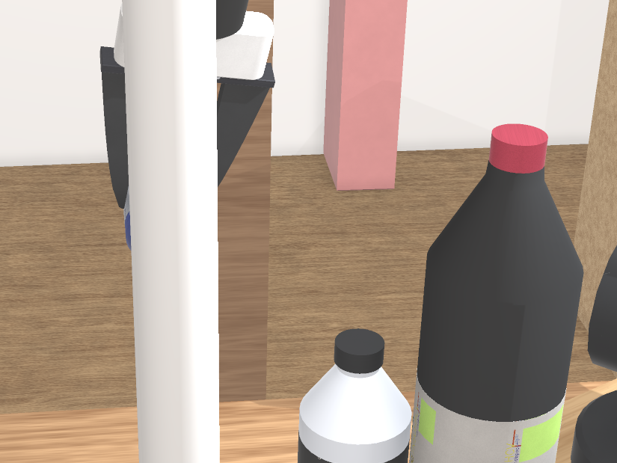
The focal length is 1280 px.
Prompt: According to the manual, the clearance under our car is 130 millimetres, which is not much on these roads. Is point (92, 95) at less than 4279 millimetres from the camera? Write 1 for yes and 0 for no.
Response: 1

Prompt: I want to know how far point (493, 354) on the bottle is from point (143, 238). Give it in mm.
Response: 225

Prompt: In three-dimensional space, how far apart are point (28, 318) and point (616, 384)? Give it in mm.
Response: 1942

